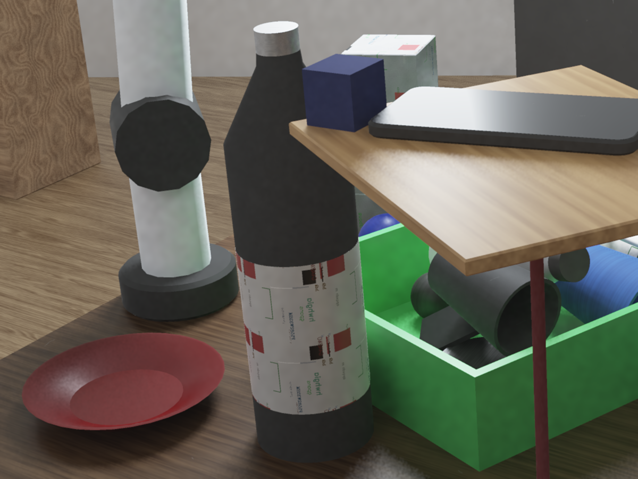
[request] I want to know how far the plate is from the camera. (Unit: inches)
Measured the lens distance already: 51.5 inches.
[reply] 51.5 inches
